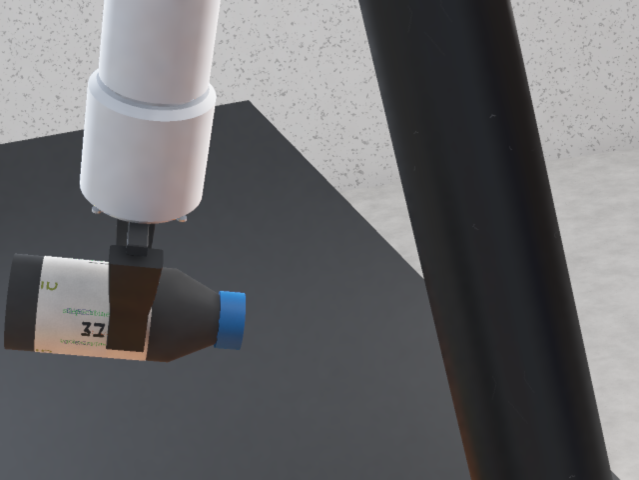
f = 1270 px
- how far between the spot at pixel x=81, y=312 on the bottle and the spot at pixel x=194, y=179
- roughly 94 millimeters
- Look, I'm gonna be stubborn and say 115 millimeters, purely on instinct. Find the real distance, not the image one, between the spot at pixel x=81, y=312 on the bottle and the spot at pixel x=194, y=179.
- roughly 94 millimeters
